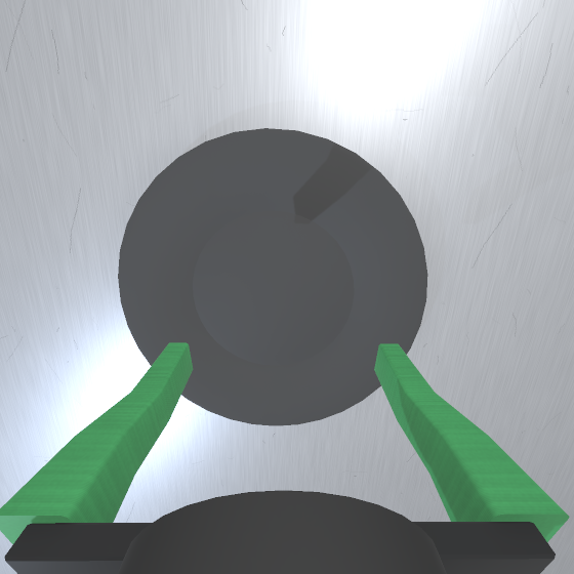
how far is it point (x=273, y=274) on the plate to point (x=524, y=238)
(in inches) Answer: Roughly 6.6 inches in a straight line.
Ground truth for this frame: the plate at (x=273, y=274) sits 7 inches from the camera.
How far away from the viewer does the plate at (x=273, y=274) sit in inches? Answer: Using the given value, 7 inches.
